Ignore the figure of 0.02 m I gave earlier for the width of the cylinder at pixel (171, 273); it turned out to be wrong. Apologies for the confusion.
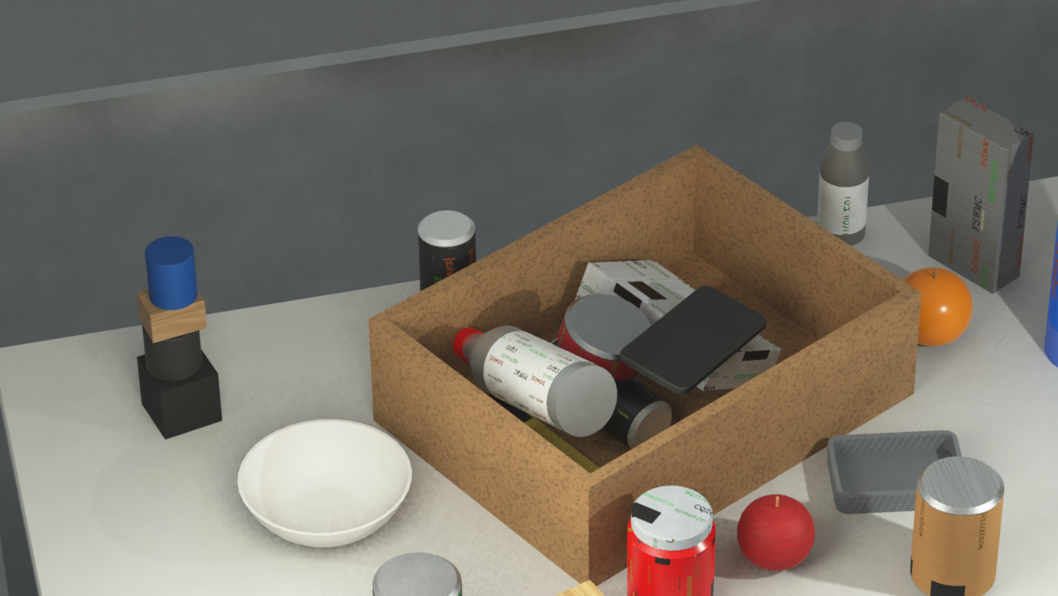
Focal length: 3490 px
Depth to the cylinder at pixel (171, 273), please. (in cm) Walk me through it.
Physical size ≈ 4.2 cm
Edges: (147, 275), (195, 270)
Apparent size = √((195 − 147)² + (275 − 270)²) = 48 px
Depth = focal length × physical size ÷ apparent size = 3490 × 4.2 ÷ 48 = 305.4 cm
